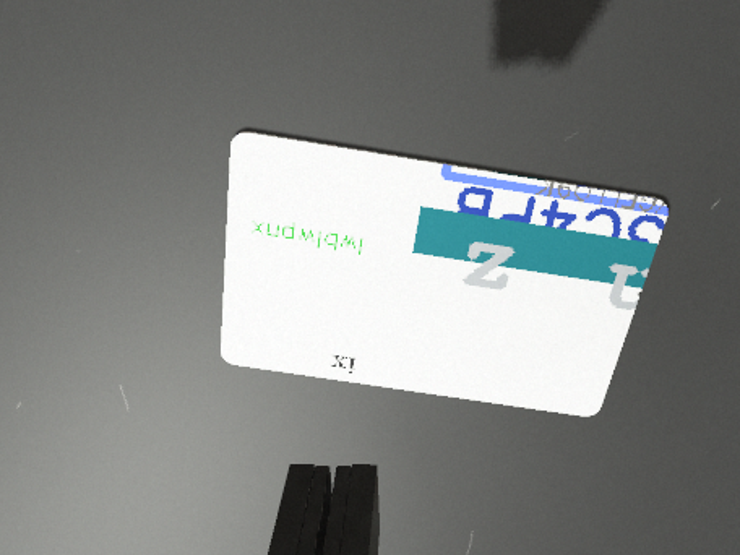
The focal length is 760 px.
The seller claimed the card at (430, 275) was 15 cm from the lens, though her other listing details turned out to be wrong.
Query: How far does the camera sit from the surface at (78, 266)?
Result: Roughly 16.4 cm from the viewpoint.
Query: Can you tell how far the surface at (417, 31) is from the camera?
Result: Roughly 13.6 cm from the viewpoint.
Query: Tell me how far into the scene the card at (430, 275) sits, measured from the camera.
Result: Somewhere near 15.8 cm.
